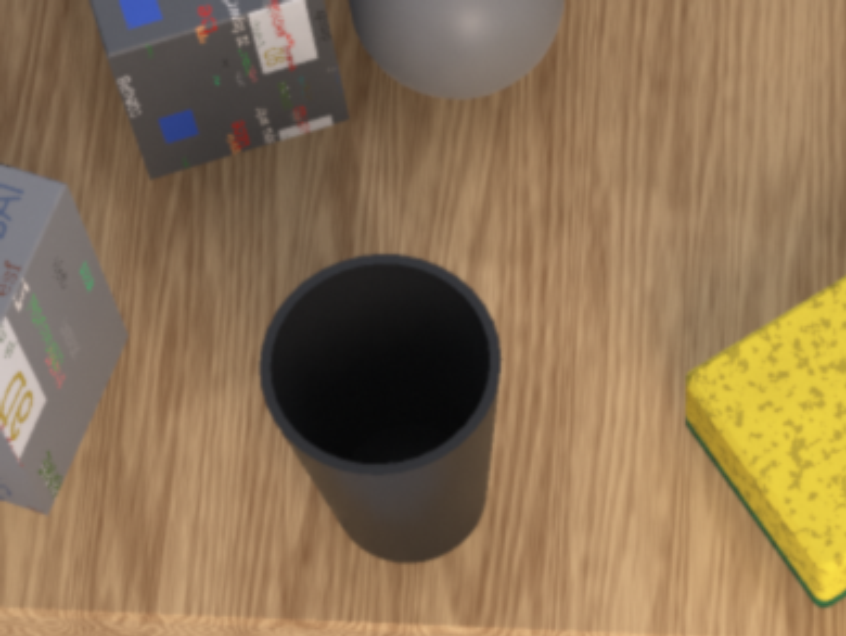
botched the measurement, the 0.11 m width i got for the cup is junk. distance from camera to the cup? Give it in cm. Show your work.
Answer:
Real size ≈ 6.3 cm
Endpoints: (301, 464), (497, 339)
Size in the image = √((497 − 301)² + (464 − 339)²) = 232 px
Focal length ≈ 3130 px
Distance = focal length × real size ÷ size in the image = 3130 × 6.3 ÷ 232 = 85.0 cm
